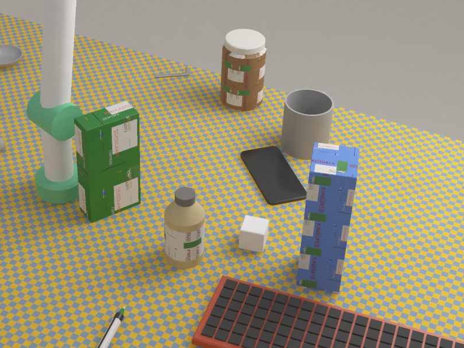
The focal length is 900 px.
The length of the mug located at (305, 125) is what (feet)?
0.4 ft.

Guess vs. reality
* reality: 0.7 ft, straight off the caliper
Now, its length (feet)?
0.7 ft.

